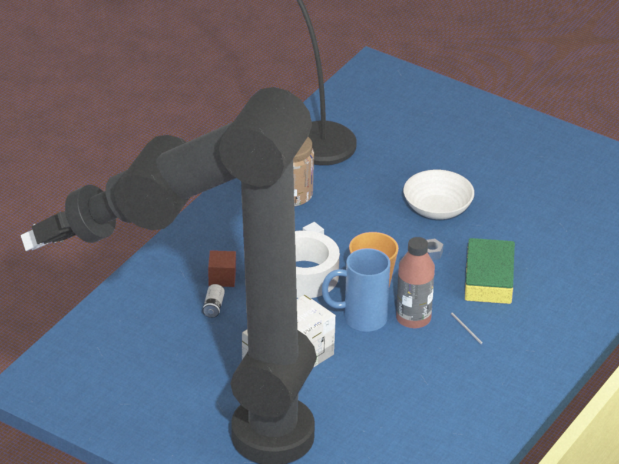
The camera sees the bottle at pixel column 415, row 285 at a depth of 379 cm.
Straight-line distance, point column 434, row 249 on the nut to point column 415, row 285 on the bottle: 21 cm.
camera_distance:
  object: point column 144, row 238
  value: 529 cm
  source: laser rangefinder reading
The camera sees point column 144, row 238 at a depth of 529 cm.
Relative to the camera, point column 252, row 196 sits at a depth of 333 cm.
